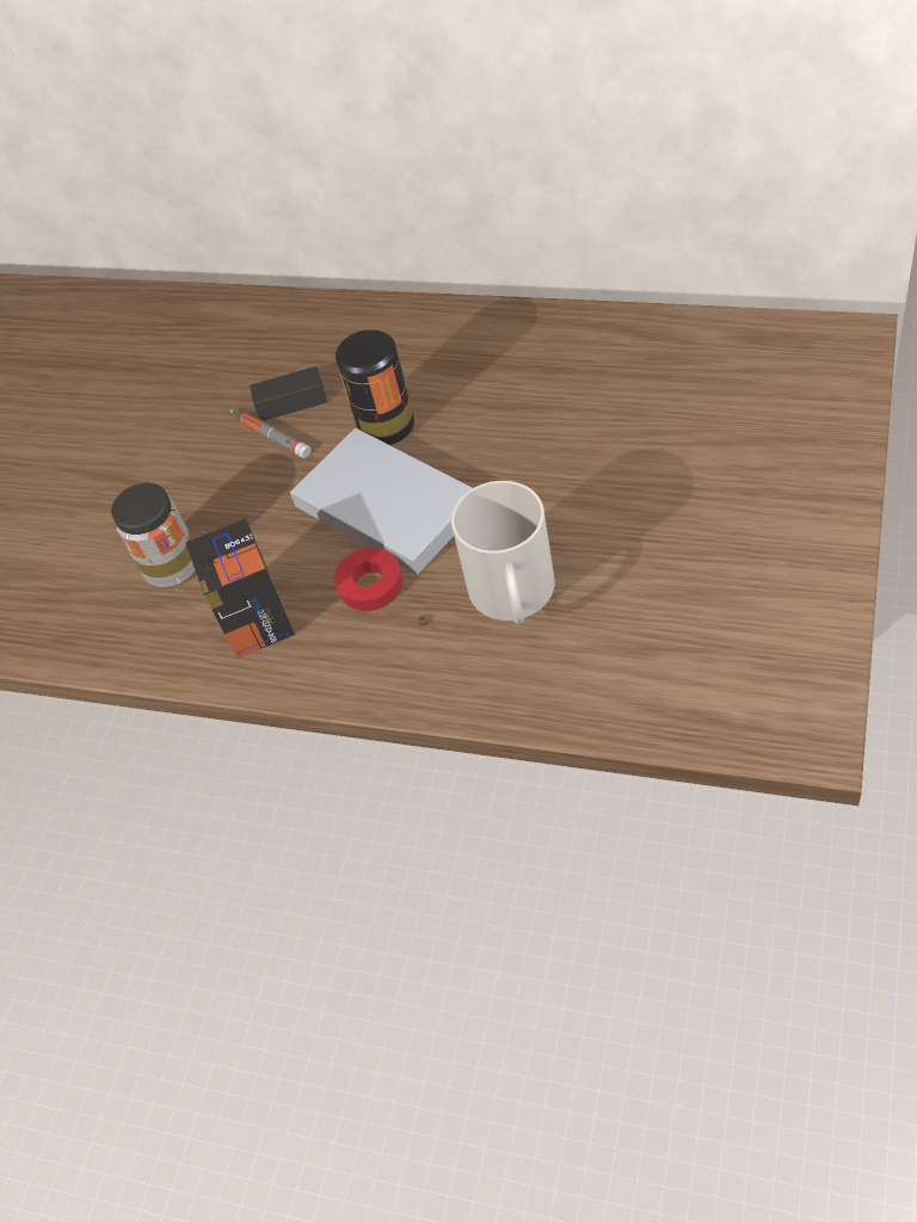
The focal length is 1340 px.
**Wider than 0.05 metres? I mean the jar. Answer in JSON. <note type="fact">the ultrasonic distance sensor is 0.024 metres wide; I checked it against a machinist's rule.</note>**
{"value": true}

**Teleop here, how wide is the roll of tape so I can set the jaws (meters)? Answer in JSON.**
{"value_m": 0.07}

